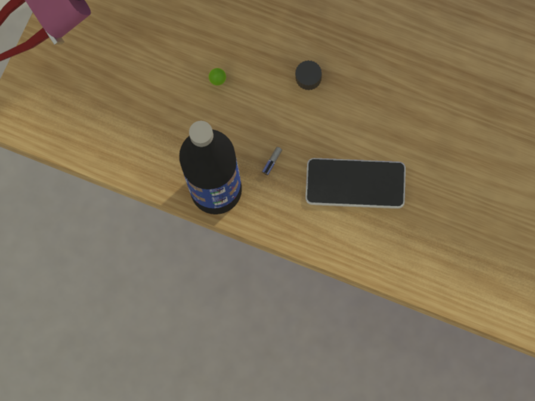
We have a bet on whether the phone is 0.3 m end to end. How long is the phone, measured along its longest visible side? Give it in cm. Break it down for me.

Distance from the camera ~ 220.5 cm
Endpoints: (306, 181), (404, 185)
Size in pixels = sqrt((404 - 306)**2 + (185 - 181)**2) = 98 px
Focal length ~ 1510 px
Physical size = distance from the camera * size in pixels / focal length = 220.5 * 98 / 1510 = 14.3 cm
